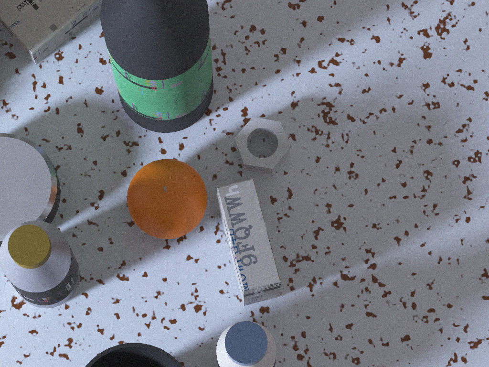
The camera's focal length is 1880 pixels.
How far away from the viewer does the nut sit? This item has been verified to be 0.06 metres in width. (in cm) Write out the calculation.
True size ≈ 6.0 cm (as stated)
Endpoints: (234, 141), (290, 150)
Size in pixels = sqrt((290 - 234)^2 + (150 - 141)^2) = 57 px
Distance = focal length * true size / size in pixels = 1880 * 6.0 / 57 = 197.9 cm
